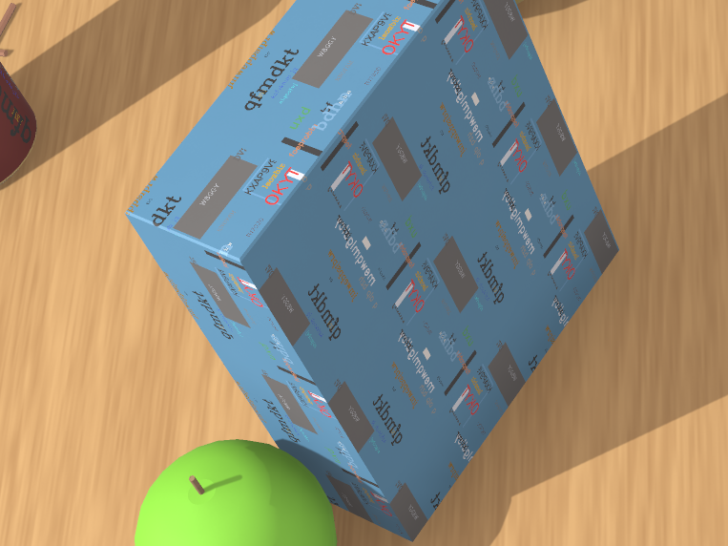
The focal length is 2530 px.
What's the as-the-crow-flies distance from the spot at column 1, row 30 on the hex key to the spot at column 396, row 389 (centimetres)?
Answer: 40.6 centimetres
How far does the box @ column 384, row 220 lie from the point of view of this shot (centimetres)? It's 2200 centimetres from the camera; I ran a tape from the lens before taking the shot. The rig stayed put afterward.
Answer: 2200 centimetres can't be right. It looks like about 94 centimetres.
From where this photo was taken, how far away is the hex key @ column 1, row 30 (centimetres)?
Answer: 129.4 centimetres
